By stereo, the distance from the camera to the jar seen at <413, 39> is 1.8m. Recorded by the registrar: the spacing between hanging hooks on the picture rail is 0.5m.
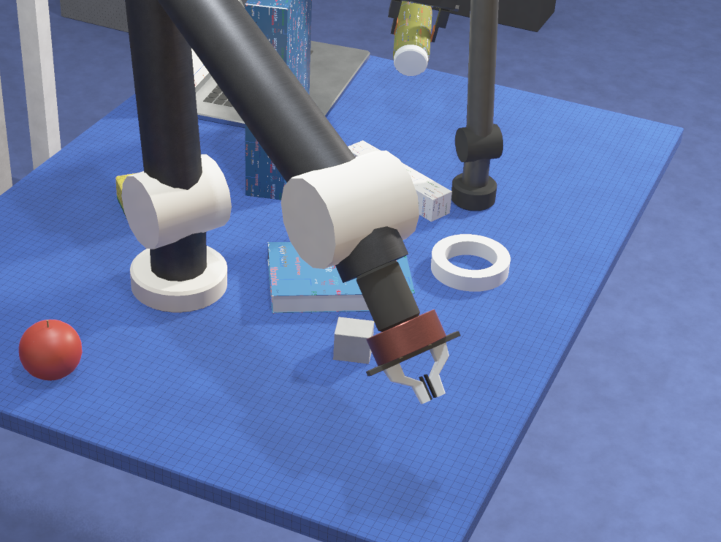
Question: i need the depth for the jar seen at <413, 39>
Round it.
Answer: 1.8m.

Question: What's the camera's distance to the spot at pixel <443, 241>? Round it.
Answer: 1.6m.

